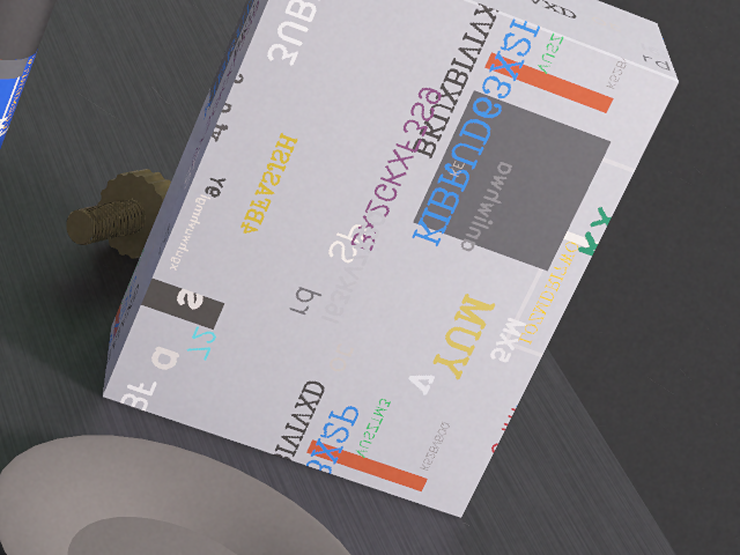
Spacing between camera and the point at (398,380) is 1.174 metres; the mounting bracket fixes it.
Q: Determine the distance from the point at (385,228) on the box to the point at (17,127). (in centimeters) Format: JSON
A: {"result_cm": 32.5}
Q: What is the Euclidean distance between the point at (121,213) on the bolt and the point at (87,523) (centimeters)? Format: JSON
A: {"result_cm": 25}
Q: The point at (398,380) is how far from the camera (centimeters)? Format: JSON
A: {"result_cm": 117.4}
